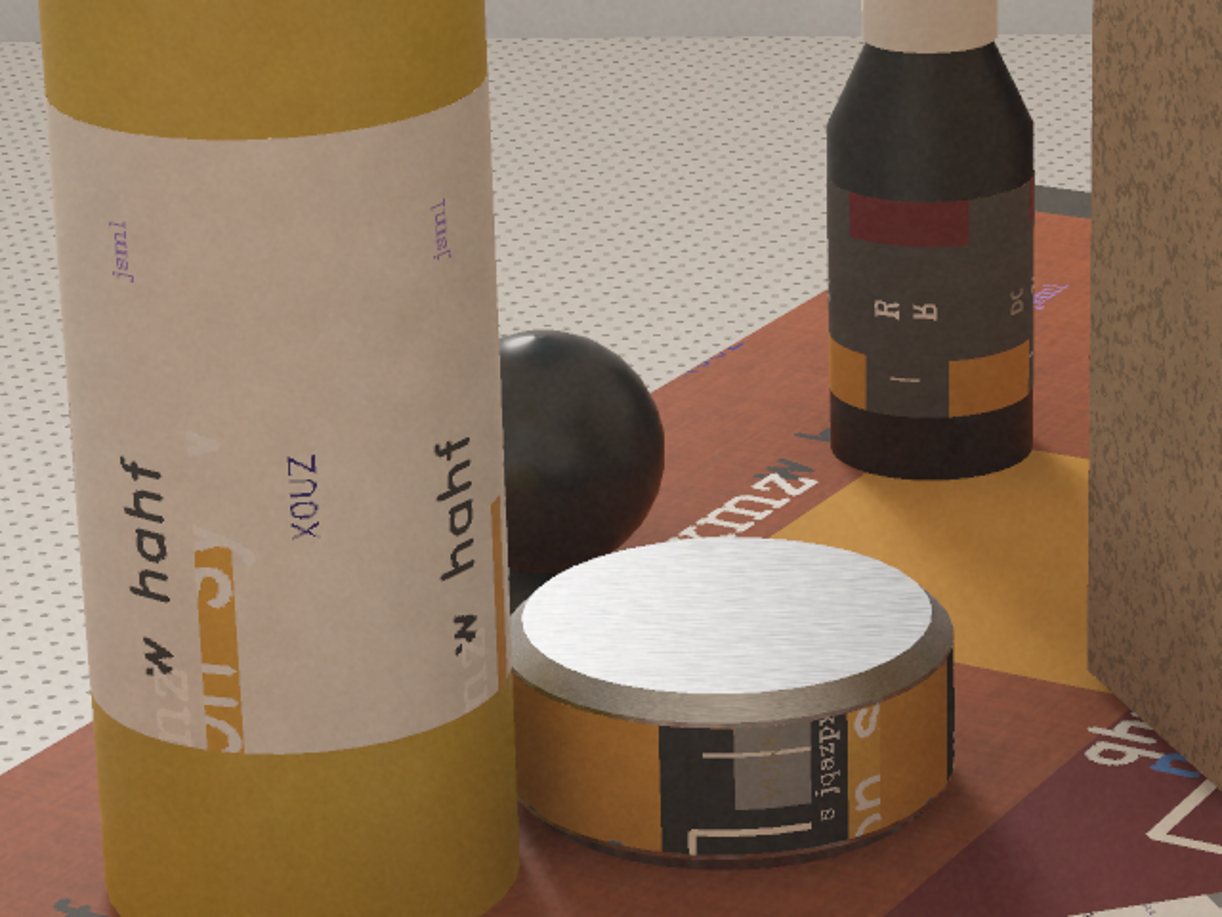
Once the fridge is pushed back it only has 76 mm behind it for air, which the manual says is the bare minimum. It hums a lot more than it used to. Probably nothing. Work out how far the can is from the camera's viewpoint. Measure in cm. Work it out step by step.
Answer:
Physical span ≈ 8.2 cm
Edge pixels: (515, 710), (954, 696)
Span in the image = √((954 - 515)² + (710 - 696)²) = 439 px
Focal length ≈ 4420 px
Distance = focal length × physical span / span in the image = 4420 × 8.2 / 439 = 82.6 cm
